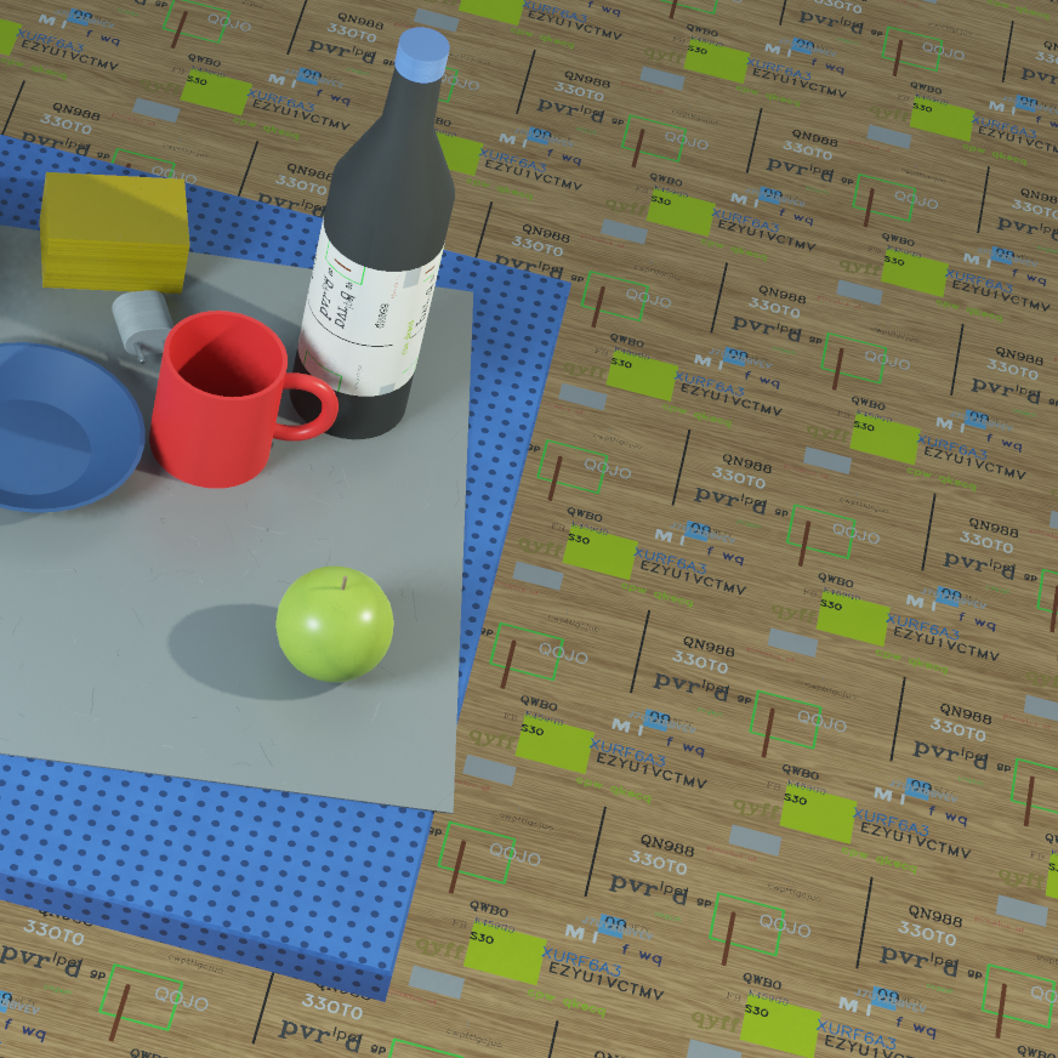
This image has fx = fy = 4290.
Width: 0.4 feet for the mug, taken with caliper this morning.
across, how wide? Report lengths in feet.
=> 0.4 feet.
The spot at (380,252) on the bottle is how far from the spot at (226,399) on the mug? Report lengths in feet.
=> About 0.5 feet.
